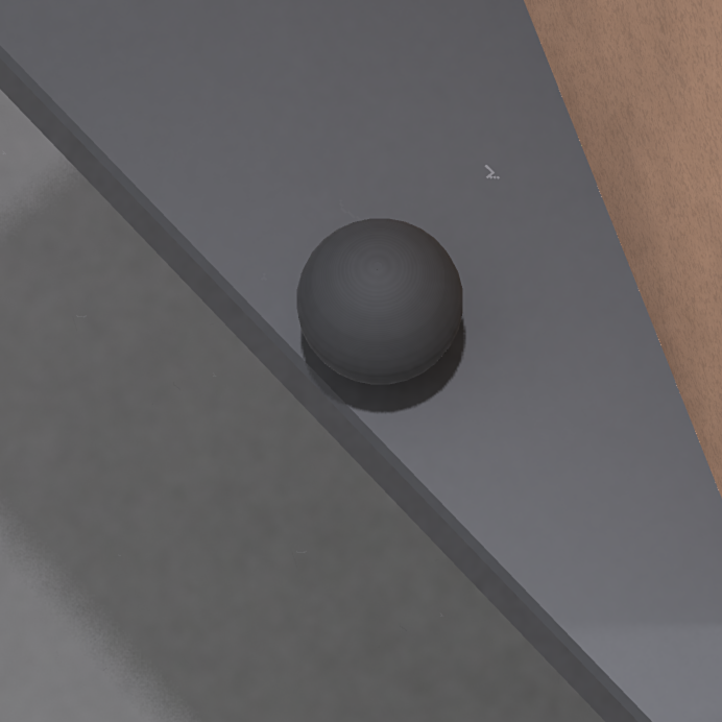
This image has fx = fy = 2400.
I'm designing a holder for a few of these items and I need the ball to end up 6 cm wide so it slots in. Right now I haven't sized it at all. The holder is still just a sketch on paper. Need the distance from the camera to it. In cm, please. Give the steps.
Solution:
Real size ≈ 3.9 cm
Edges: (296, 301), (461, 301)
Apparent size = 461 - 296 = 165 px
Distance from the camera = focal length · real size / apparent size = 2400 · 3.9 / 165 = 56.7 cm
